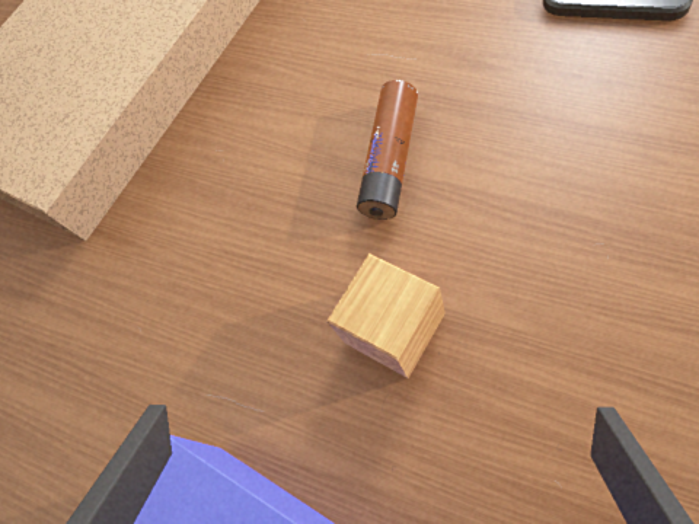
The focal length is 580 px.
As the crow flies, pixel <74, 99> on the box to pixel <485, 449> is 251 mm.
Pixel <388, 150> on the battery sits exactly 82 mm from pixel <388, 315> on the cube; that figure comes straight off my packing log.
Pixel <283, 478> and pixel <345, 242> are 103 mm apart.
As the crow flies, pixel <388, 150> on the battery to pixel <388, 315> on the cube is 82 mm.
